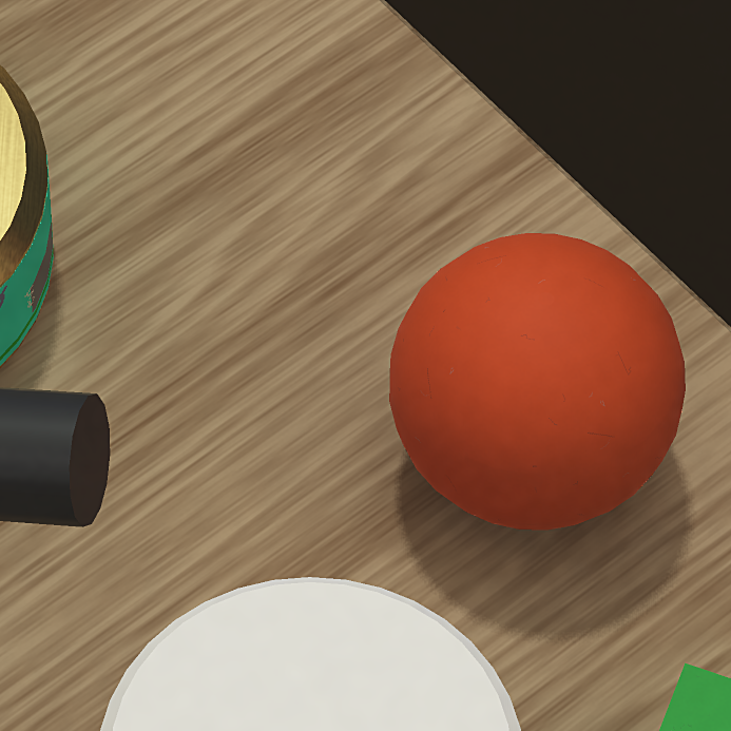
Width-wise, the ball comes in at 5.6 cm.
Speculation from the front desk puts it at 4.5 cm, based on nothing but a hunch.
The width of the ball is 5.6 cm.
